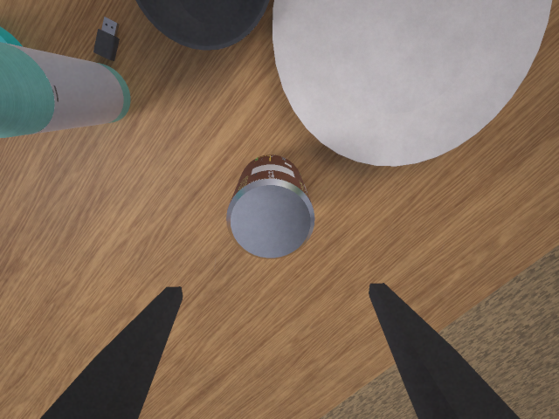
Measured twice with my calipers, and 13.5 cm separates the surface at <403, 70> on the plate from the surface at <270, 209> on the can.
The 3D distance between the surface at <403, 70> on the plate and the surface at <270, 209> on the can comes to 13.5 cm.
